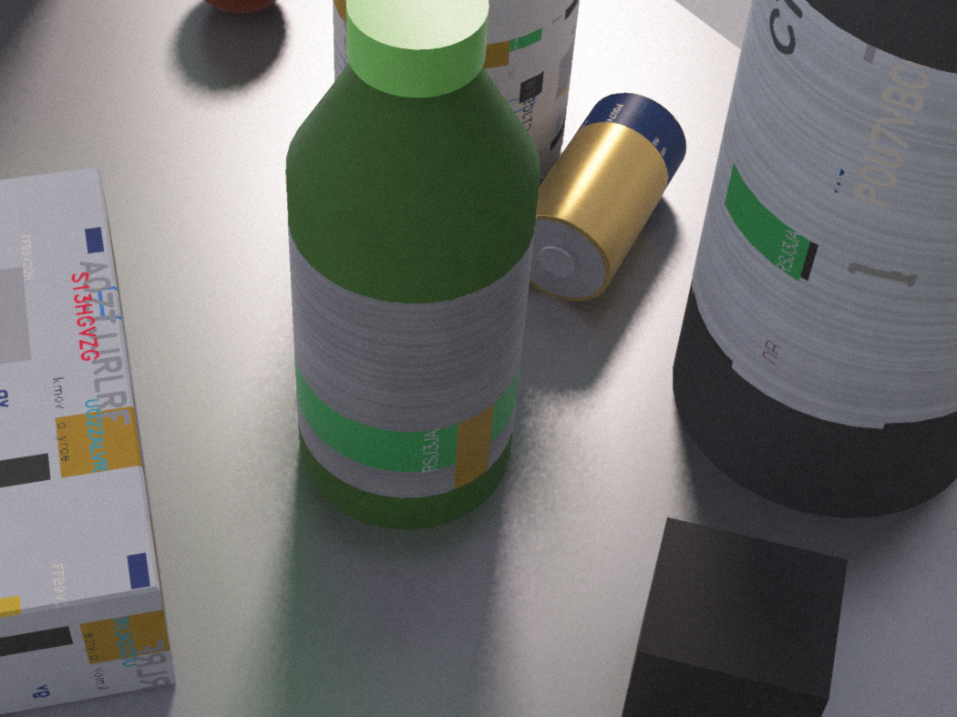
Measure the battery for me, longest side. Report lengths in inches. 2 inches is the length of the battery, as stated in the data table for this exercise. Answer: 2 inches.
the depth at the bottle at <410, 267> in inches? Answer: 11 inches.
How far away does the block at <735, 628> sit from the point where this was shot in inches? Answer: 11.3 inches.
